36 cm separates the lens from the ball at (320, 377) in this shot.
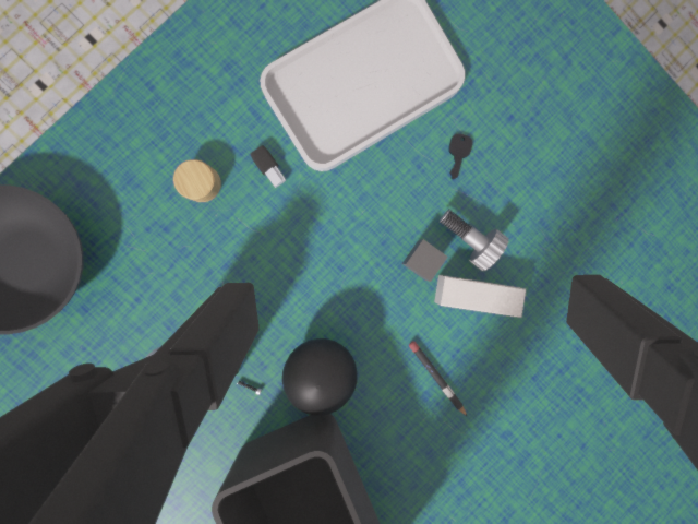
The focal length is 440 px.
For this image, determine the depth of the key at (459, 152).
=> 42 cm from the camera.
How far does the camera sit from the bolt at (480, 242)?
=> The depth is 39.8 cm.
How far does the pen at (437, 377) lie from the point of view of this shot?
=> The camera is 41.9 cm from the pen at (437, 377).
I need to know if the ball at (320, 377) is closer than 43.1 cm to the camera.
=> yes
